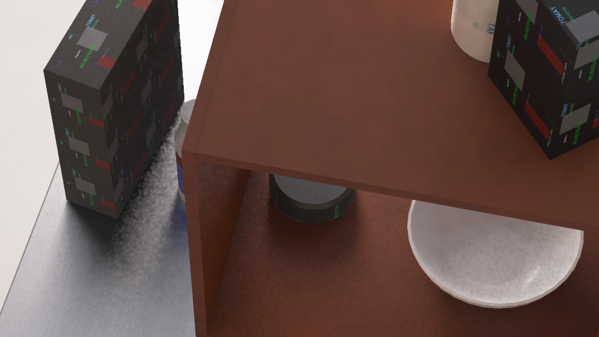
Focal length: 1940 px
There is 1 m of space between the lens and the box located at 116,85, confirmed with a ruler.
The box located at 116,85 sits 1 m from the camera.
